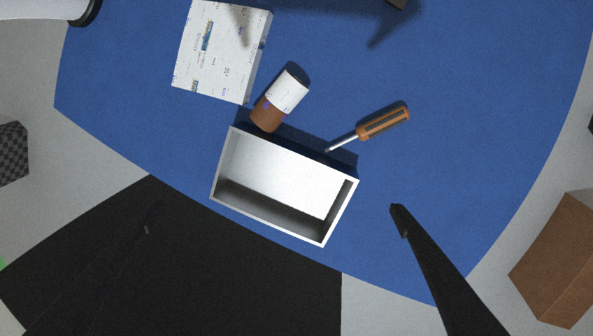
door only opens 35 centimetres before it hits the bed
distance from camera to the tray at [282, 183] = 31.2 centimetres.
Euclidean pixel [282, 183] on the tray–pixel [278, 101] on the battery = 10.2 centimetres.
